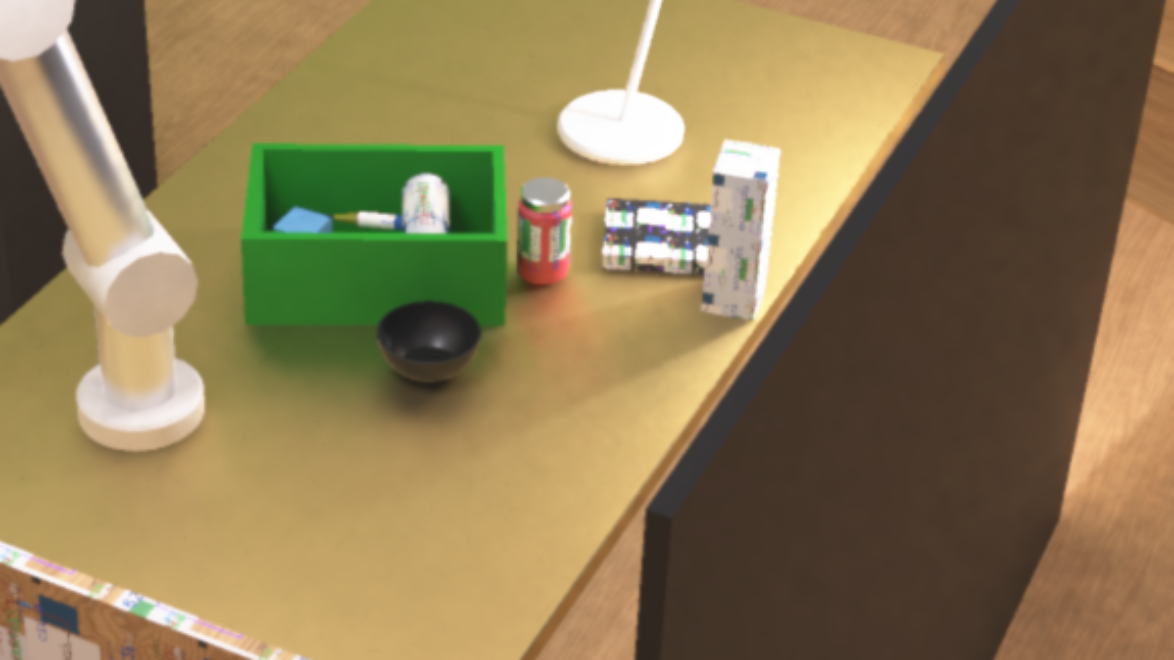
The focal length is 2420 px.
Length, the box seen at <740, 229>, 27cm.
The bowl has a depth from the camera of 358cm.
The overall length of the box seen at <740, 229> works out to 27cm.
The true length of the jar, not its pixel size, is 17cm.
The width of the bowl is 15cm.
